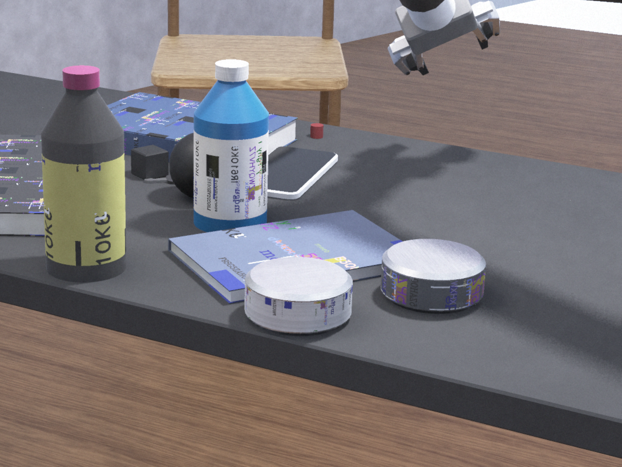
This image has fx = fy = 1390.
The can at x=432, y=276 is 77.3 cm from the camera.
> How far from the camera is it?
77.3 cm
